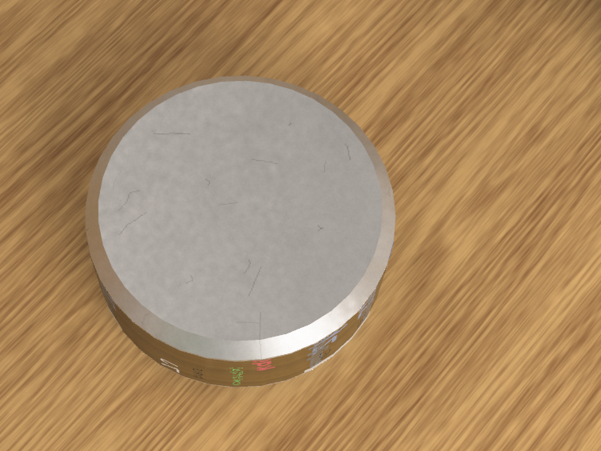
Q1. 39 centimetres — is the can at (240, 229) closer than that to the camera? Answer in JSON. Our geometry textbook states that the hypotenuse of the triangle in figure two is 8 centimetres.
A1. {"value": true}

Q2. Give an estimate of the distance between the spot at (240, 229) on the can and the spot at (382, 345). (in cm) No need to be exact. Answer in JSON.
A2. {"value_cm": 6}

